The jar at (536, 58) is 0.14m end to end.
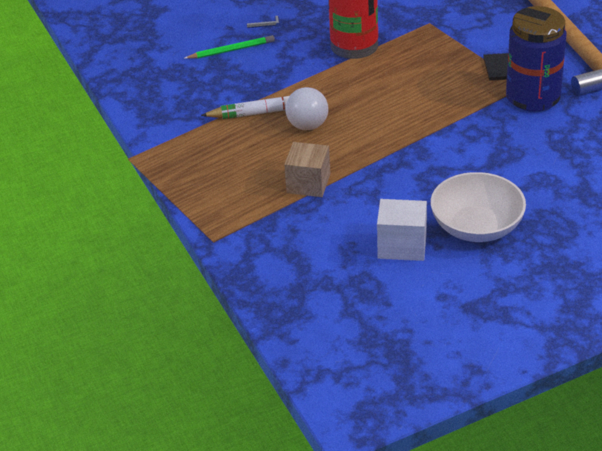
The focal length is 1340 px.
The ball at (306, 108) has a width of 0.06m.
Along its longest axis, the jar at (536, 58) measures 0.14m.
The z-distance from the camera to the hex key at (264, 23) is 1.98m.
